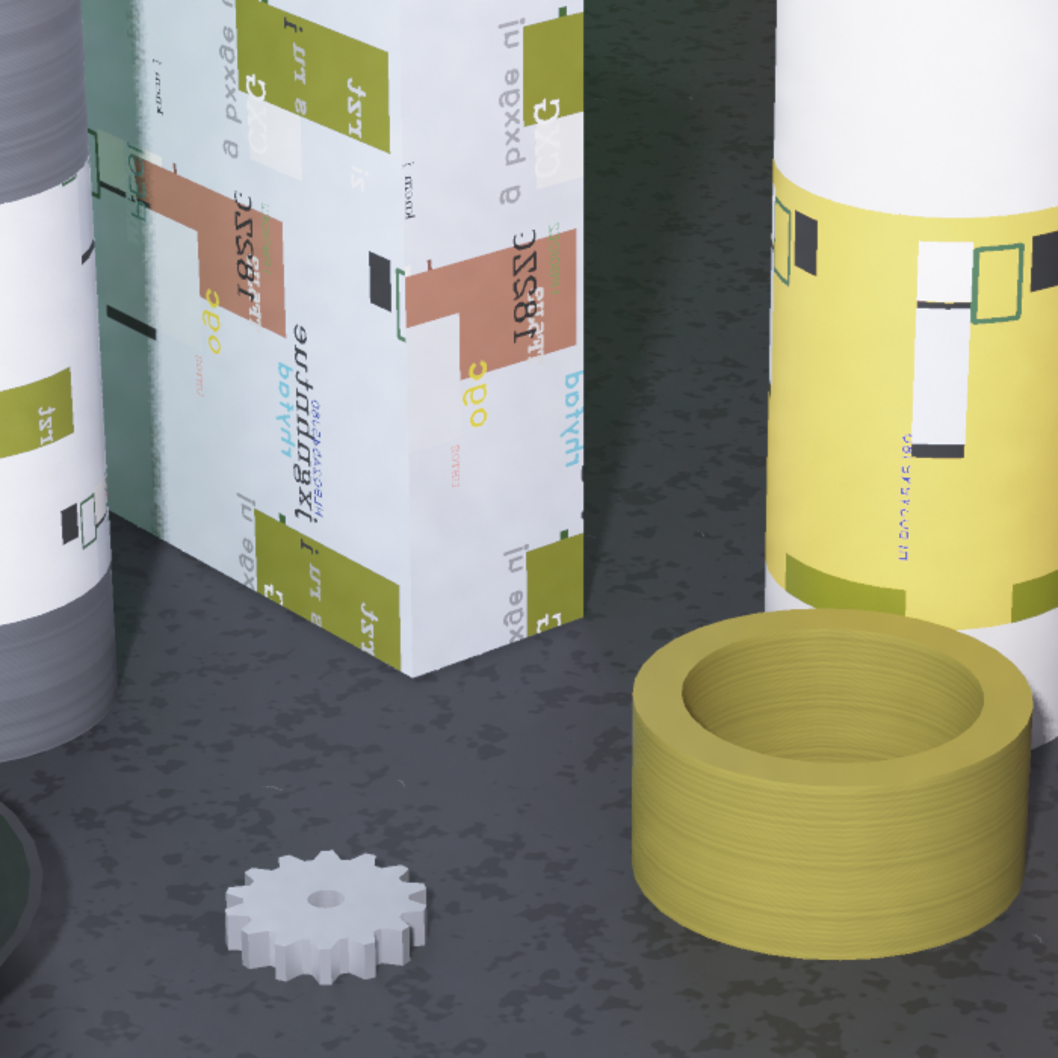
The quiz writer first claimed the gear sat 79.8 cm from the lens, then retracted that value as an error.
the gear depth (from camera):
105.4 cm
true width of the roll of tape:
9.8 cm
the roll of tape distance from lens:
104.2 cm
